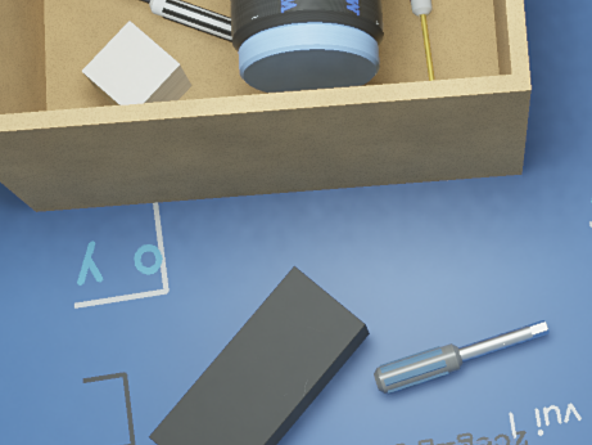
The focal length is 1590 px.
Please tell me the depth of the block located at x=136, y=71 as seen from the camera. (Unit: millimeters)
961
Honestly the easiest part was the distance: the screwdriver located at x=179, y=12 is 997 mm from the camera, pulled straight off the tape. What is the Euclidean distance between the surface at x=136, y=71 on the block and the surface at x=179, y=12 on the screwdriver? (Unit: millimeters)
58
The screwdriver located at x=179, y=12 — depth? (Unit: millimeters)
997
